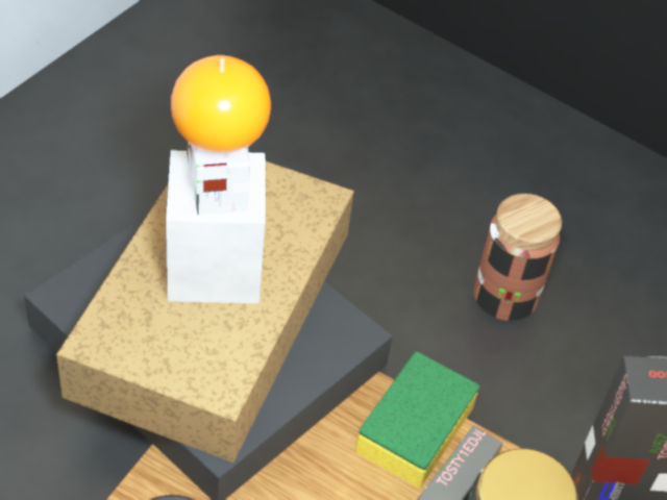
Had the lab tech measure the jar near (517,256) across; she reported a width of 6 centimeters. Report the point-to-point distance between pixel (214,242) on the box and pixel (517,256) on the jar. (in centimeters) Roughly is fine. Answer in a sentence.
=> Between pixel (214,242) on the box and pixel (517,256) on the jar, the distance is 28 centimeters.
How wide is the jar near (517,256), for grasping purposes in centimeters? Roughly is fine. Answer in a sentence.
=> The width across the jar near (517,256) works out to 6 centimeters.
